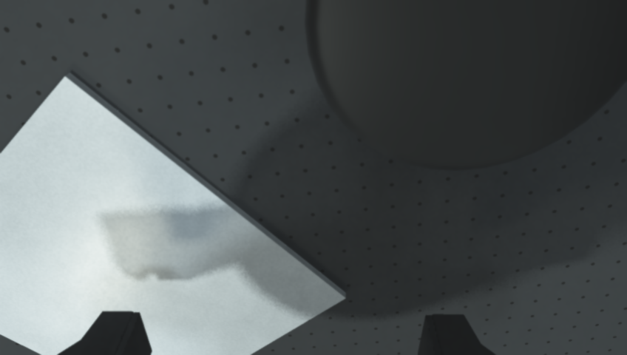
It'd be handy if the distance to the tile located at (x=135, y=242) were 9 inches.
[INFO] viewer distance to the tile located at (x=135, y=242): 6 inches
